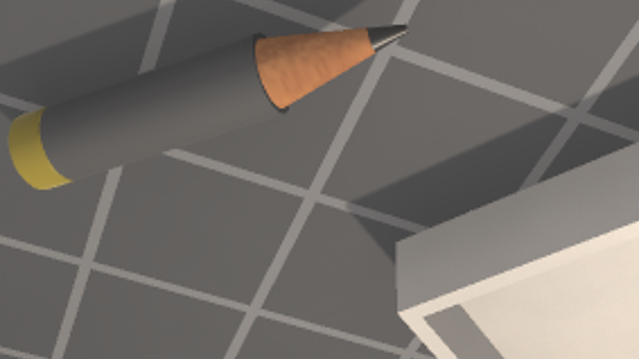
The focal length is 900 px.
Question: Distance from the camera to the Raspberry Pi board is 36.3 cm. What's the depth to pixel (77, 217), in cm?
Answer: 24.1cm

